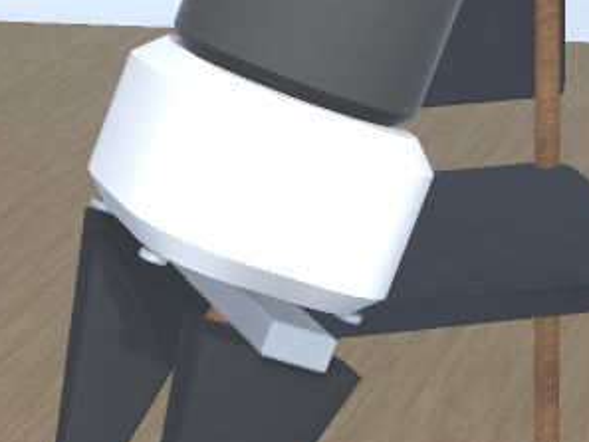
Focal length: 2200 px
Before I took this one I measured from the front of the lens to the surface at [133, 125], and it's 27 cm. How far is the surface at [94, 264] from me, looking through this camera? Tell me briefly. The camera is 29.6 cm from the surface at [94, 264].
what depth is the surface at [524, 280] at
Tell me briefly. The depth is 150.1 cm.
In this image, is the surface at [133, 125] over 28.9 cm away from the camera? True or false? False.
